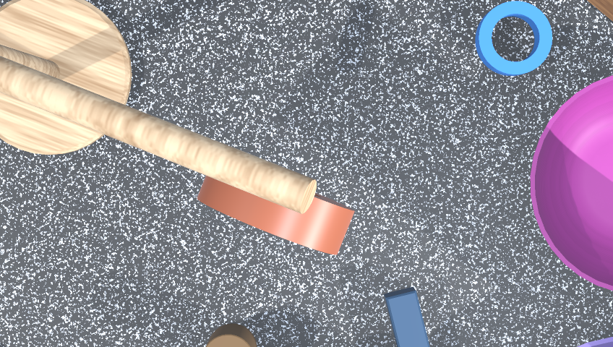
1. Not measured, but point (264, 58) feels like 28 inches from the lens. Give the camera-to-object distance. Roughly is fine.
In camera coordinates, point (264, 58) has a depth of 35 inches.
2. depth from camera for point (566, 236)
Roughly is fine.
The z-distance from the camera to point (566, 236) is 34 inches.
